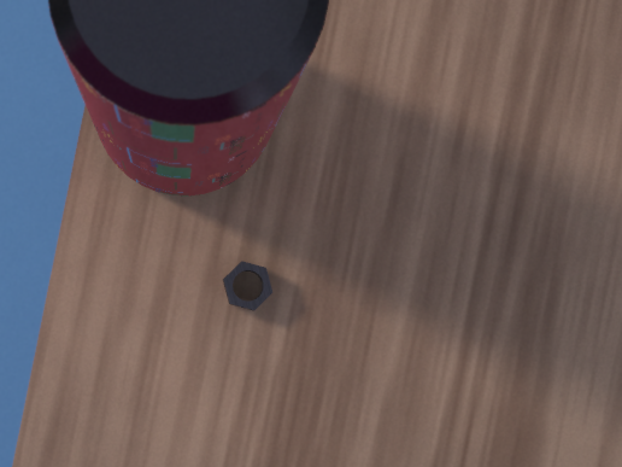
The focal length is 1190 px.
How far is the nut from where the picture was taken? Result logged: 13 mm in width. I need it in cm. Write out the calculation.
Actual size = 1.3 cm (your figure)
Endpoints: (229, 303), (265, 267)
Size in the image = sqrt((265 - 229)**2 + (303 - 267)**2) = 51 px
Depth = focal length * actual size / size in the image = 1190 * 1.3 / 51 = 30.3 cm
